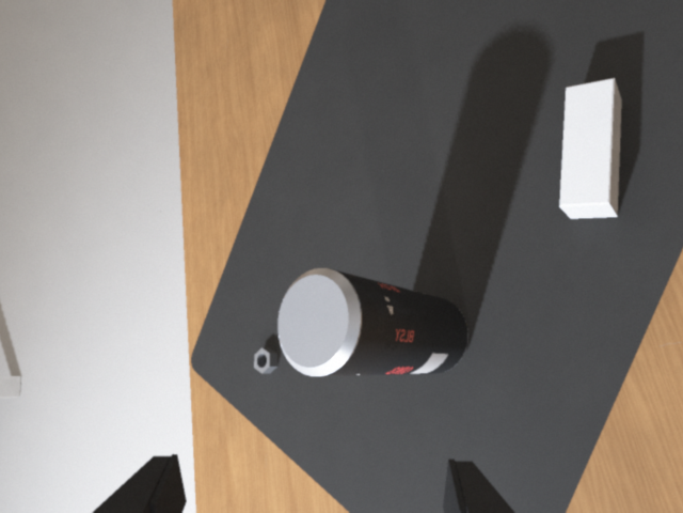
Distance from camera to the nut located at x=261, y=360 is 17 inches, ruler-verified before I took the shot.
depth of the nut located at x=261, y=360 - 17 inches
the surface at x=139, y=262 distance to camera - 70.7 inches
